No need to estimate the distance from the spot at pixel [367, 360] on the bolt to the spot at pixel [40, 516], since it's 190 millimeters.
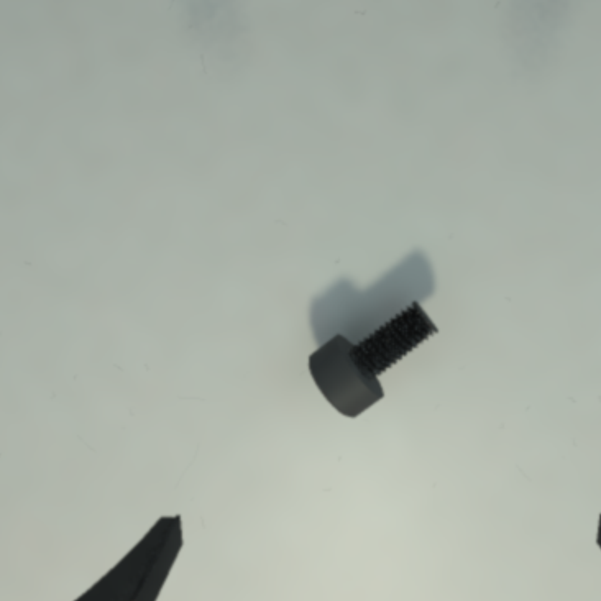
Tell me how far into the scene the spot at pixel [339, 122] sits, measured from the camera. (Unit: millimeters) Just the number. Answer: 213
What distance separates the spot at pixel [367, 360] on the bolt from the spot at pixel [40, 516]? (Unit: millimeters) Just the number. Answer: 190
